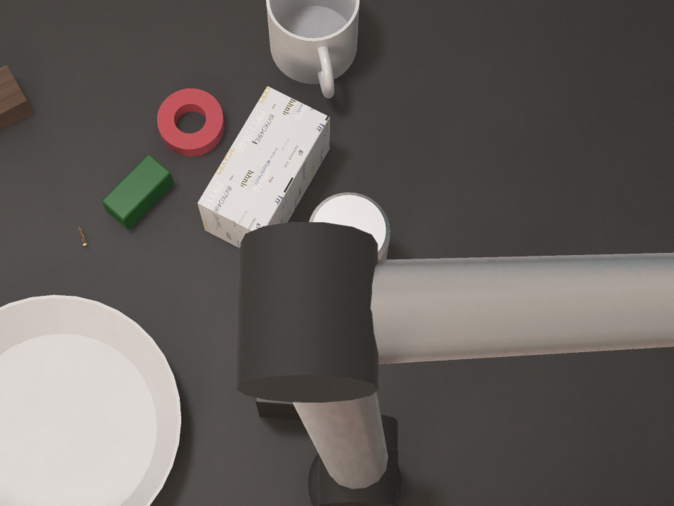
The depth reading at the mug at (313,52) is 126.5 centimetres.
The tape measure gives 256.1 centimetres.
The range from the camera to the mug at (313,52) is 256.1 centimetres.
